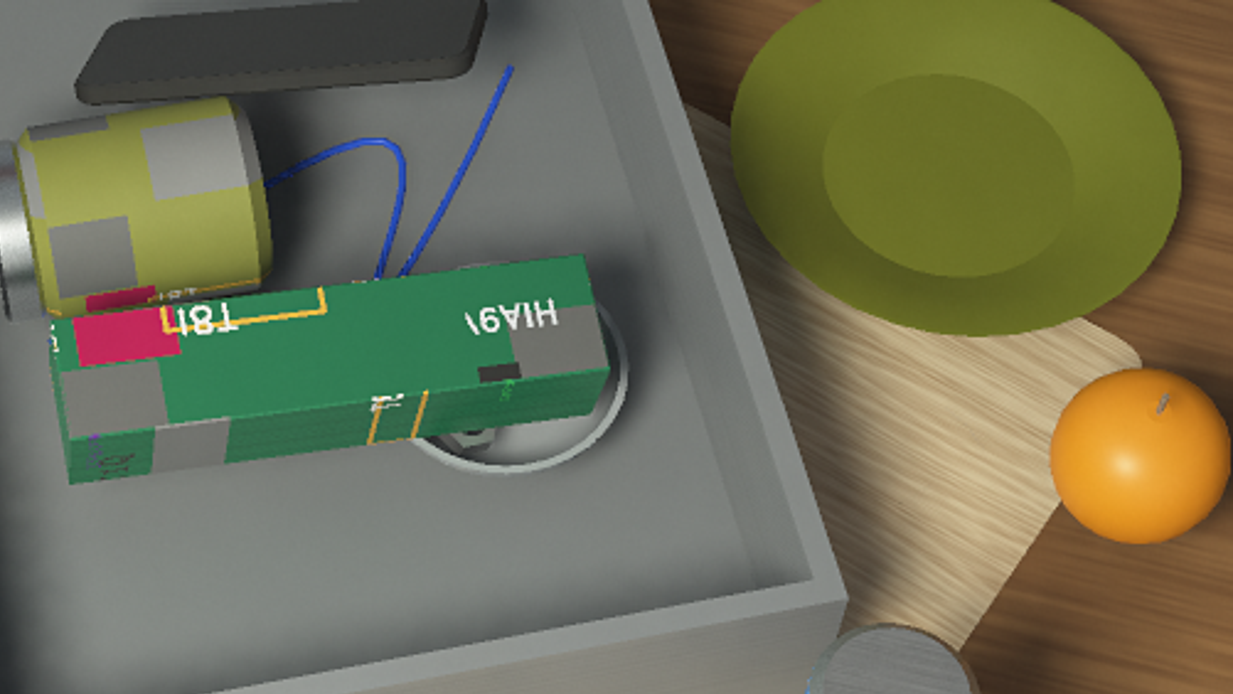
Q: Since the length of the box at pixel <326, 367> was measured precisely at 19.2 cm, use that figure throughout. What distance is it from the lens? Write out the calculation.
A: Actual size = 19.2 cm (as stated)
Endpoints: (57, 402), (601, 330)
Size in pixels = √((601 − 57)² + (402 − 330)²) = 549 px
Focal length ≈ 2960 px
Depth = focal length × actual size / size in pixels = 2960 × 19.2 / 549 = 103.5 cm
